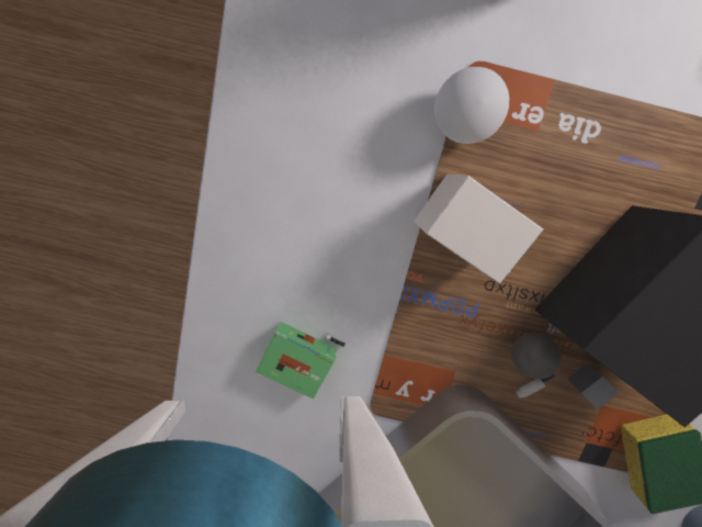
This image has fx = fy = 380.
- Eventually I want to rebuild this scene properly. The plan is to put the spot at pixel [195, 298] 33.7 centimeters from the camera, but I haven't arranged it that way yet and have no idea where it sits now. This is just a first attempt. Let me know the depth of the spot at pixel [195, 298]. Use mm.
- Maybe 385 millimetres.
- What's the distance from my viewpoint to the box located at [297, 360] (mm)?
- 371 millimetres from the camera.
